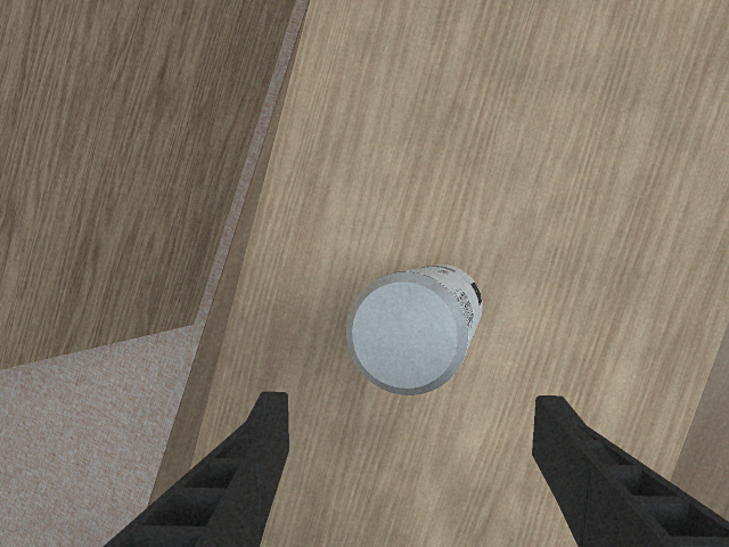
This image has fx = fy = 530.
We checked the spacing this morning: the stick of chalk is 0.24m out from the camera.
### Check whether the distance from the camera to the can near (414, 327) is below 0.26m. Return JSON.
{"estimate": true}

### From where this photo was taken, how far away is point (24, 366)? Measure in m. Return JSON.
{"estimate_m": 1.22}

